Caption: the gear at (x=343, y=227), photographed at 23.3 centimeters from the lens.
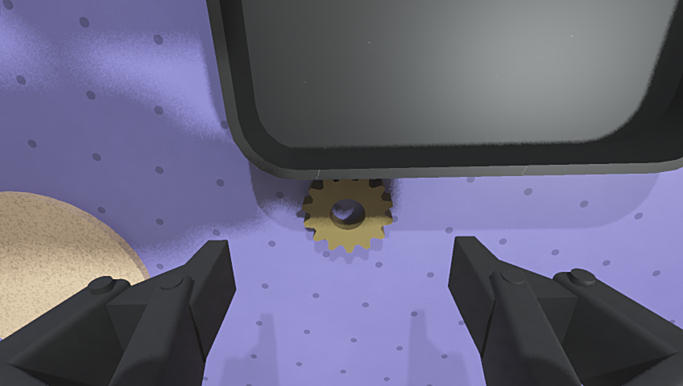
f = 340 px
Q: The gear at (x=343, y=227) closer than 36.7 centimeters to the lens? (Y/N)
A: Y
